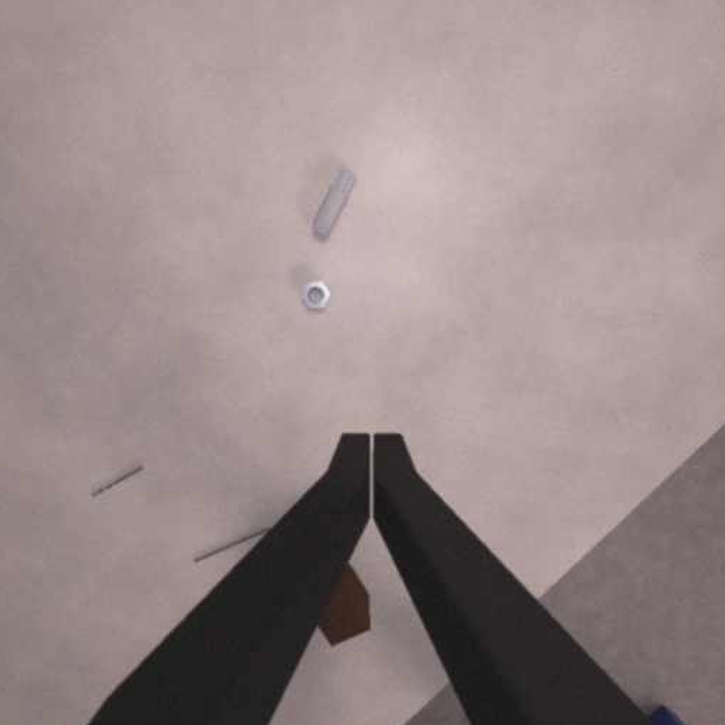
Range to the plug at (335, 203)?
About 26.6 cm
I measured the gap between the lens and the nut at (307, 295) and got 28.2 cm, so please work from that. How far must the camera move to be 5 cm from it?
23.2 cm
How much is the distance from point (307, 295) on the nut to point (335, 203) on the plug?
About 6.8 cm
